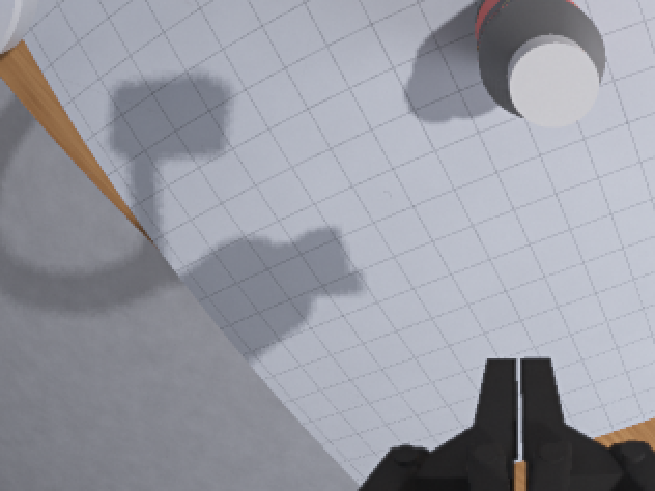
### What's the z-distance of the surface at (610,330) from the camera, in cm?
~36.3cm

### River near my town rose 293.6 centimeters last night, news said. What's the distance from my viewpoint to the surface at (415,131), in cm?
~31.9cm

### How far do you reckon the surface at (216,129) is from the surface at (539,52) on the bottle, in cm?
~20.5cm

